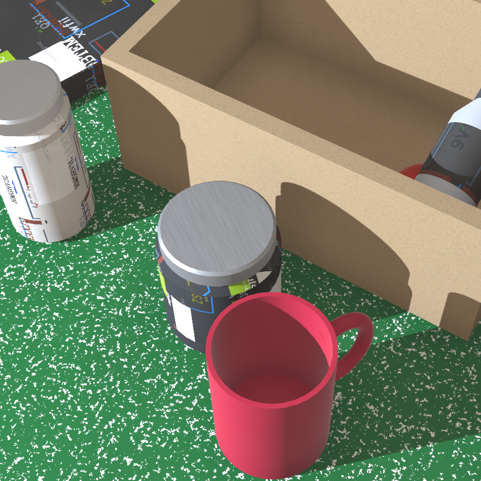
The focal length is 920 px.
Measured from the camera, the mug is 61cm away.
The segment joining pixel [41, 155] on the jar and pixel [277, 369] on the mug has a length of 21cm.
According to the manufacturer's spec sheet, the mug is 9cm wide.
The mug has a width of 9cm.
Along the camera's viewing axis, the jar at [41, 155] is 65cm out.
